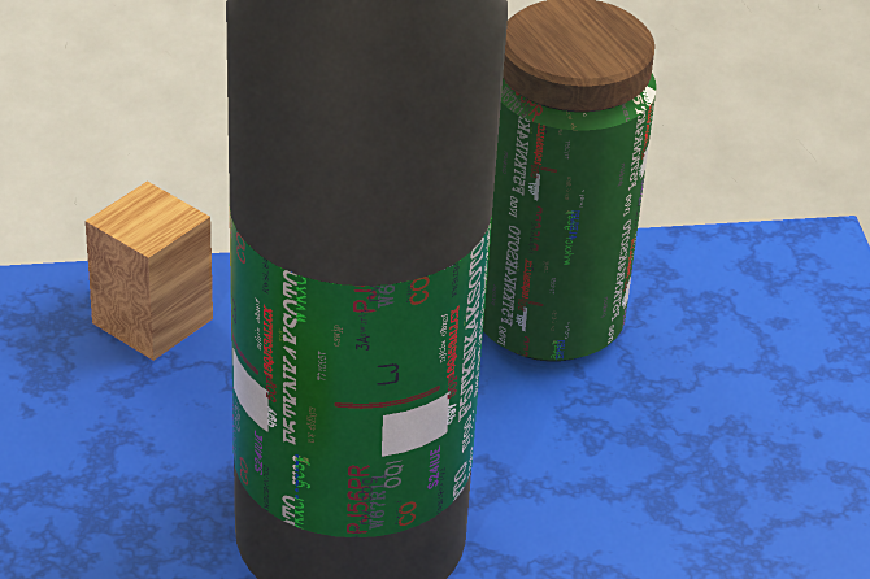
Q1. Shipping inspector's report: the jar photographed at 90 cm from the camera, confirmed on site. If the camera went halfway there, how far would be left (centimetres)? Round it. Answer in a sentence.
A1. That would be 45 cm.

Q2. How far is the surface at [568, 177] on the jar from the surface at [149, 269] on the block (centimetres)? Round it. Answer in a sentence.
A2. I get 17 cm.

